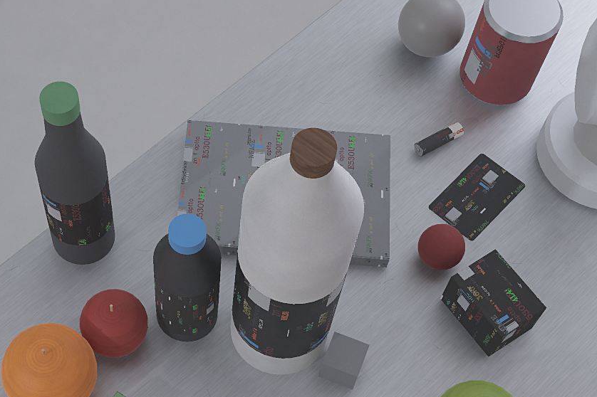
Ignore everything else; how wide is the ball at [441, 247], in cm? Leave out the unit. 4.2
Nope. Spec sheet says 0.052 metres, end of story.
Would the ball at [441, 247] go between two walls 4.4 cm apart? nope
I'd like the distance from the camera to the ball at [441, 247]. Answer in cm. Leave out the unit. 123.9
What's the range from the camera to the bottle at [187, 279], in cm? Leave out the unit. 111
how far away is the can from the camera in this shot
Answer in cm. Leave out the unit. 127.4
